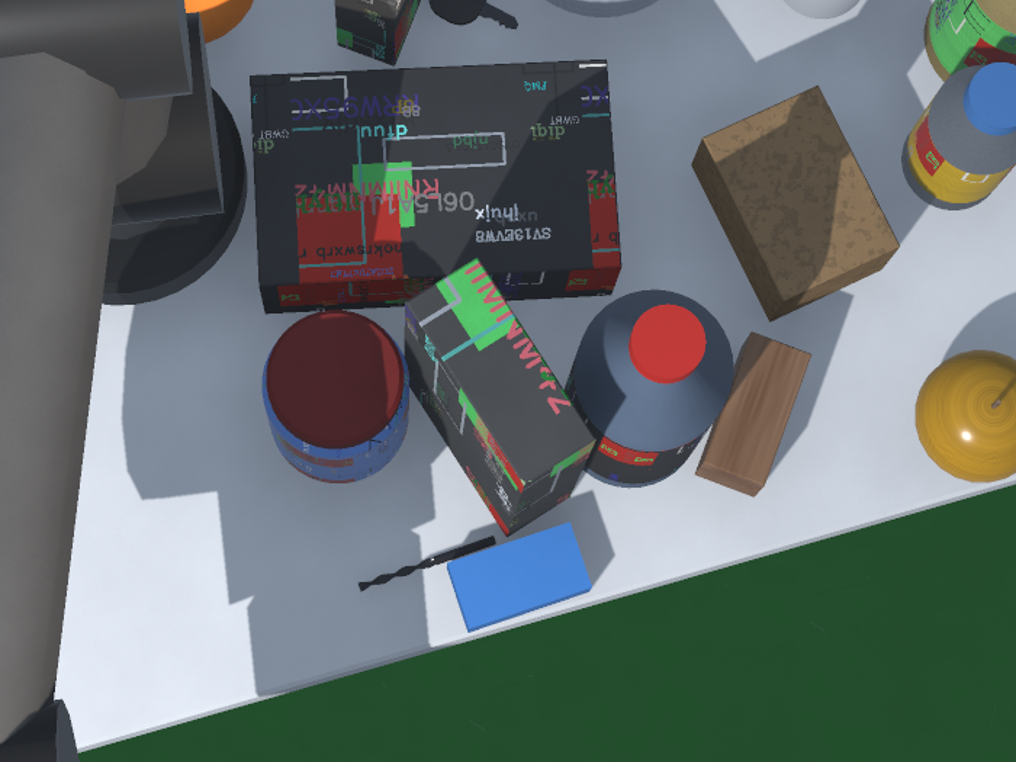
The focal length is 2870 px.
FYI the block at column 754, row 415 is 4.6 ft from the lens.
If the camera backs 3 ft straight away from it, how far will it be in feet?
7.6
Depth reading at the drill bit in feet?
4.6
